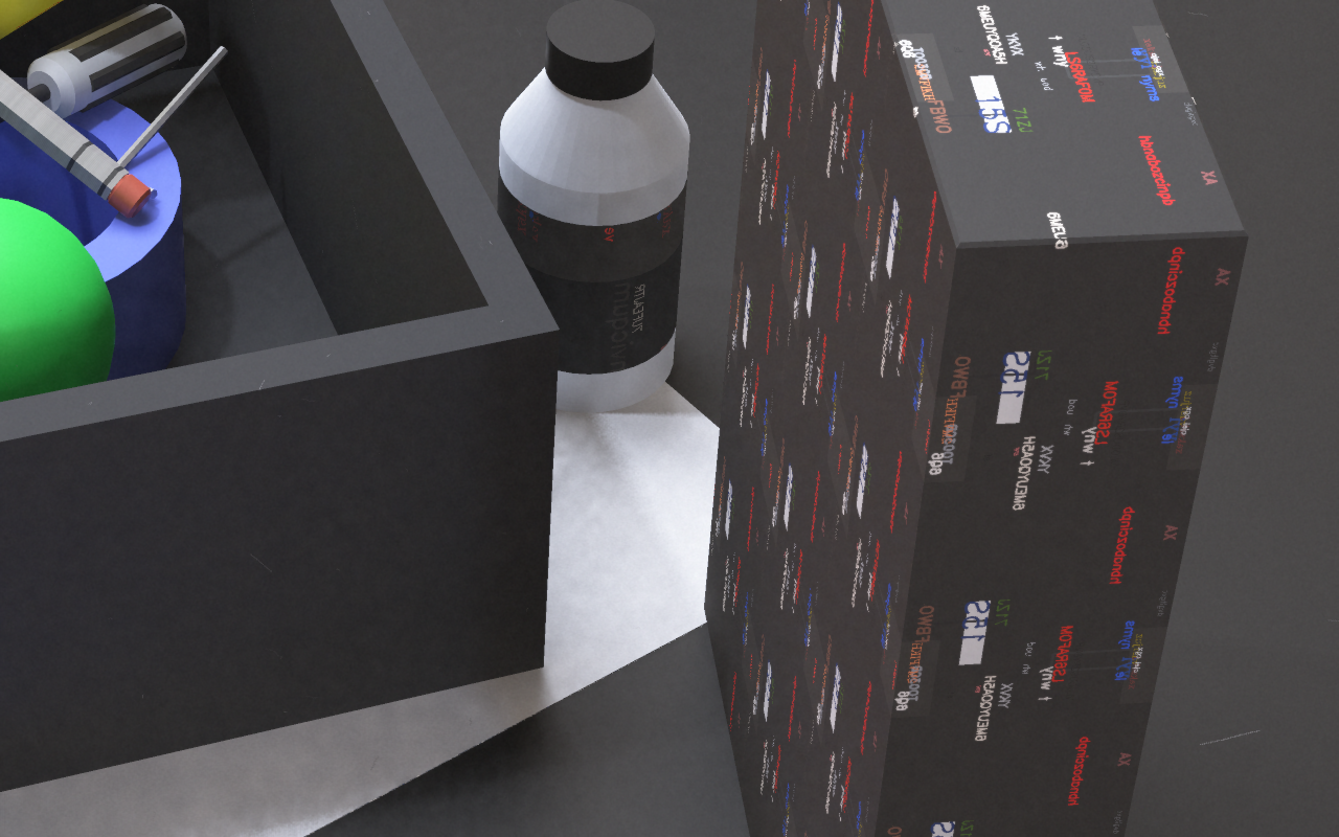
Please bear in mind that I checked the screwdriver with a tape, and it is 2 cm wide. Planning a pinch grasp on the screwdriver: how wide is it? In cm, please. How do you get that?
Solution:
Physical span ≈ 2.0 cm, as given
No estimate is needed, so the answer is 2.0 cm.
